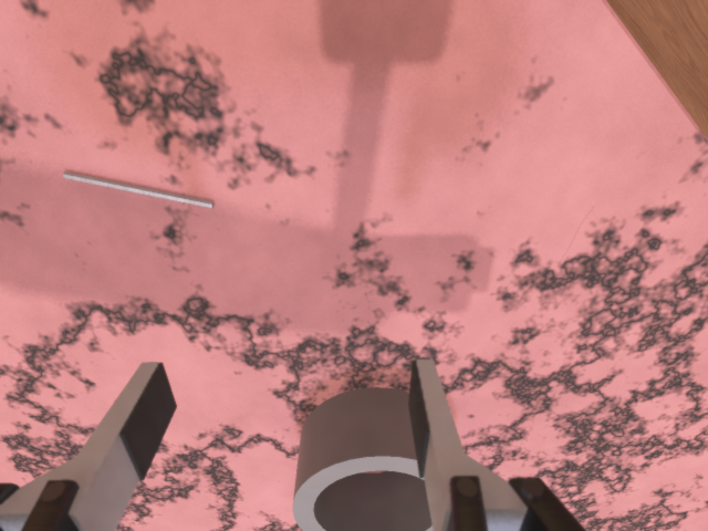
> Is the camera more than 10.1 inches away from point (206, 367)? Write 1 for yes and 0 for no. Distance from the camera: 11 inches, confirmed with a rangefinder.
1
